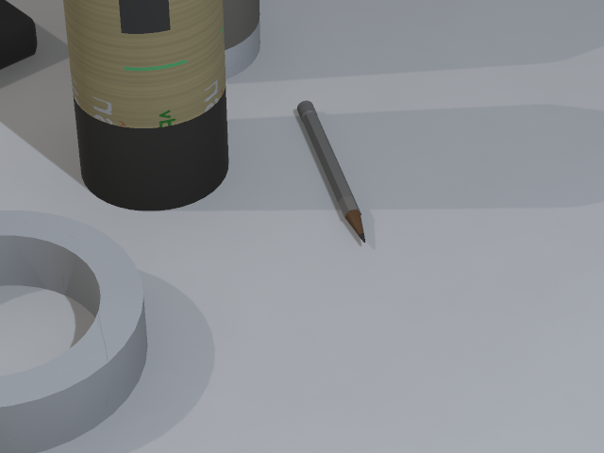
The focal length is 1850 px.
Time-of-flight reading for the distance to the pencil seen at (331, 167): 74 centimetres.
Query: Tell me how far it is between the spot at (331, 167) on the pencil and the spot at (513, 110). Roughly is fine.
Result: 9 centimetres
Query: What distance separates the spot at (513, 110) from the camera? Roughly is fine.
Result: 78 centimetres
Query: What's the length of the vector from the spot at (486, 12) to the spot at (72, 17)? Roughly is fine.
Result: 23 centimetres
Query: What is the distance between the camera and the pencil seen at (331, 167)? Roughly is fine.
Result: 74 centimetres
